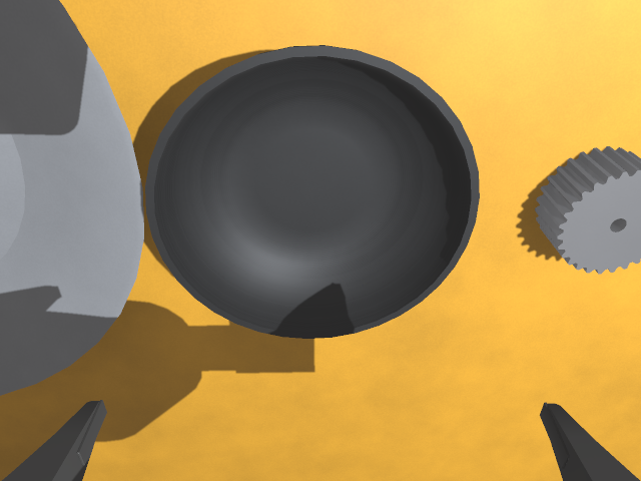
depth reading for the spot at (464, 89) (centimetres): 19.7
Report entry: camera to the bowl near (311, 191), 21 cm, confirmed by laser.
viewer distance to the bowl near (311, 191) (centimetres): 21
